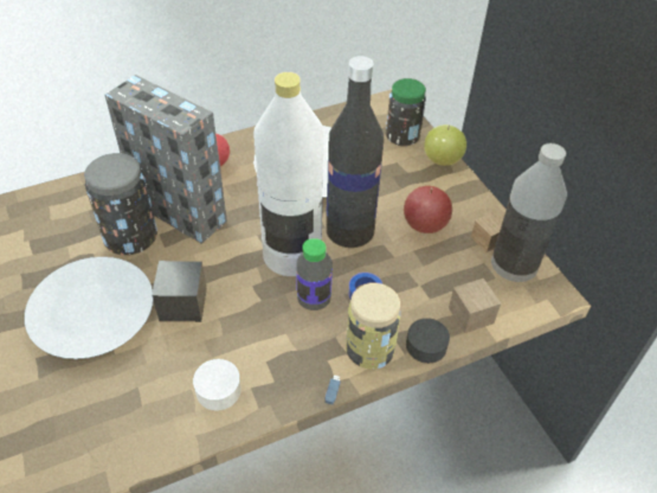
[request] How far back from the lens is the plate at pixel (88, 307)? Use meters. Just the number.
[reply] 0.956
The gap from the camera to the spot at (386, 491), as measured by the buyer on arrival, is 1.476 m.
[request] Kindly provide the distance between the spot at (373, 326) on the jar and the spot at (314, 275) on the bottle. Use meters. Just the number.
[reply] 0.122
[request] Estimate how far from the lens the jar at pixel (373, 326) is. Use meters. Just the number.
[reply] 0.832
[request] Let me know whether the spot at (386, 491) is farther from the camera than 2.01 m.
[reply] no
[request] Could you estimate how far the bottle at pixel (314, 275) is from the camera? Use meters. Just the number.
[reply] 0.91
